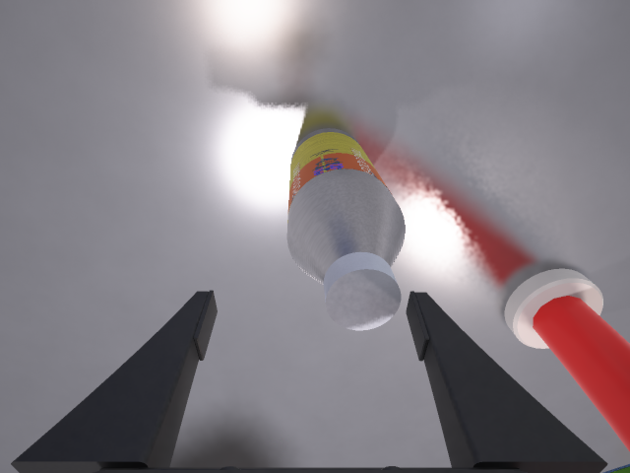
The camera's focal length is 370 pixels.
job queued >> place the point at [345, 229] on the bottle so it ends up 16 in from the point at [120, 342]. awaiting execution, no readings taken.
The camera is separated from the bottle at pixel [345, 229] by 6.4 in.
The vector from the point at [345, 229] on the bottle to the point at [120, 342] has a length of 13 in.
